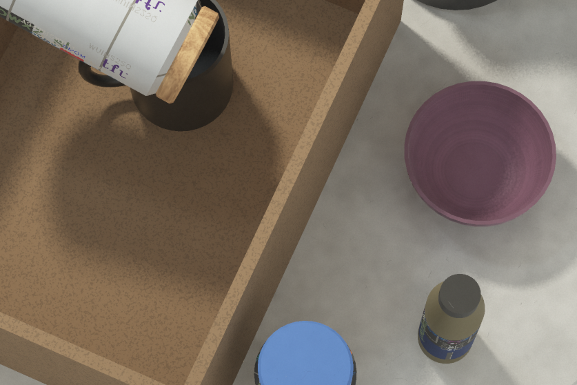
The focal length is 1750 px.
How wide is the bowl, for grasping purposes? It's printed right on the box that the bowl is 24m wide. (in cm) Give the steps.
24m can't be right, so I'll go by the picture.
Depth: about 139.4 cm
Opposite edges: (405, 153), (555, 153)
Span in pixels = 555 - 405 = 150 px
Real span = depth * span in pixels / focal length = 139.4 * 150 / 1750 = 11.9 cm
